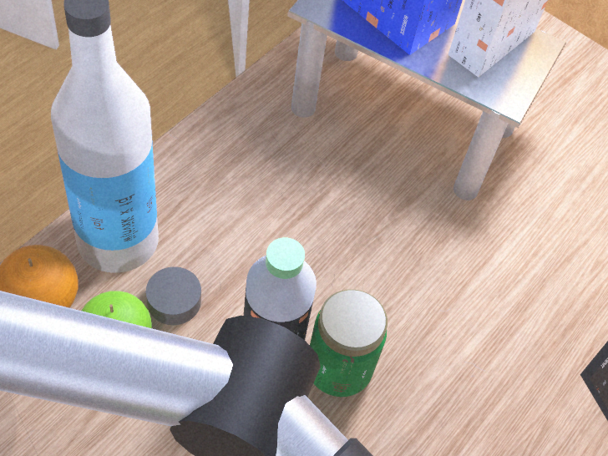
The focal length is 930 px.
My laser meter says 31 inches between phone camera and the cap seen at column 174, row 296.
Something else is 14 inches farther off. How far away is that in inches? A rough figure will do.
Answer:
45 inches
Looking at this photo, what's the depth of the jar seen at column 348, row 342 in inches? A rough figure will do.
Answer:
28 inches
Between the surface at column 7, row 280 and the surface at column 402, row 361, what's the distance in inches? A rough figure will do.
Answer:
13 inches
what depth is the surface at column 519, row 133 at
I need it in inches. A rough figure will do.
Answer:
37 inches
